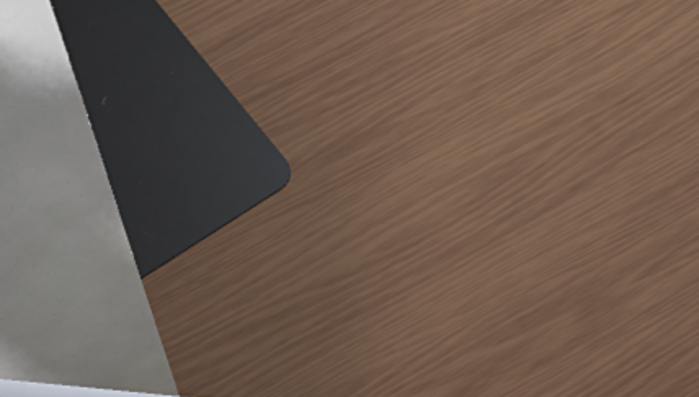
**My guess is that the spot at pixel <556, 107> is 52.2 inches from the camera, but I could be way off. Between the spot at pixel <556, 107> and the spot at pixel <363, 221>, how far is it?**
That's roughly 6.9 inches.

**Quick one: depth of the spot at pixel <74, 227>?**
36 inches or so.

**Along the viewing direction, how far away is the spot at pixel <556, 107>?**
The camera is 55.7 inches from the spot at pixel <556, 107>.

